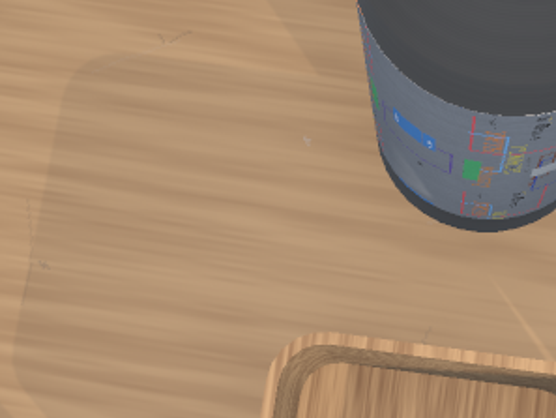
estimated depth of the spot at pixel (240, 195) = 11.5 in
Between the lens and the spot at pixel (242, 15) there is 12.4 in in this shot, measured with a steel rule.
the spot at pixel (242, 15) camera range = 12.4 in
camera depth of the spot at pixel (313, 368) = 10.8 in
